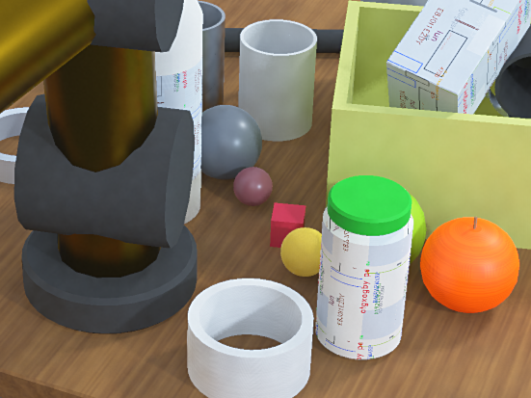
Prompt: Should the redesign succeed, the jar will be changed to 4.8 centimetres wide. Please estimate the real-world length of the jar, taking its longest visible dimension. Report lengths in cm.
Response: ~14 cm

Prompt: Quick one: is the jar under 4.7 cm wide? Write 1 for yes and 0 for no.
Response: 0

